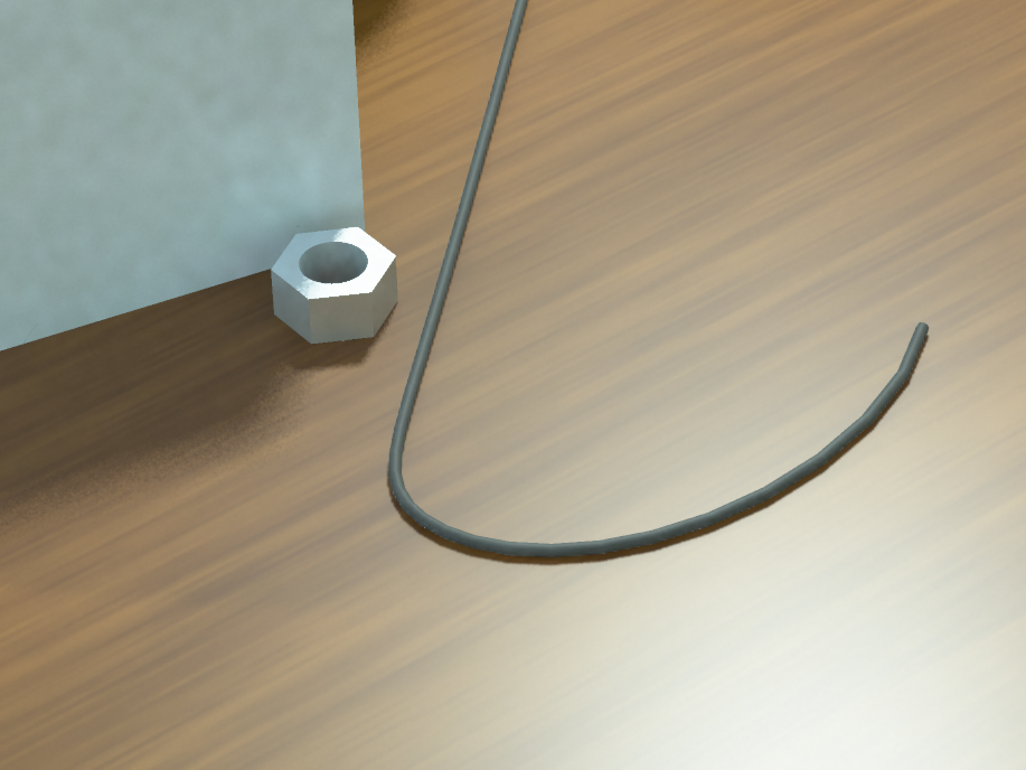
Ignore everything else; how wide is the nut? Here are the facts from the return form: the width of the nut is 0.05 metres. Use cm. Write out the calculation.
Actual size = 5.0 cm (from the question)
There's nothing to calculate: the width is 5.0 cm.
